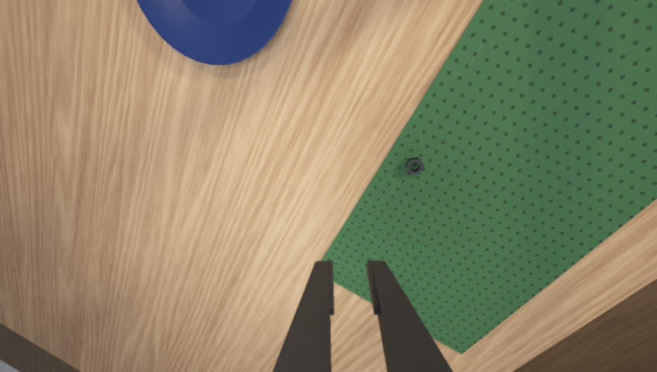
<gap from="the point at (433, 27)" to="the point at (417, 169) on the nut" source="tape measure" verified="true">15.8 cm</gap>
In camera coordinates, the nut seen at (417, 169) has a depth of 32.3 cm.
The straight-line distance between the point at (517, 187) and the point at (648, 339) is 165.7 cm.
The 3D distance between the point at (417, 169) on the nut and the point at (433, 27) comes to 15.8 cm.
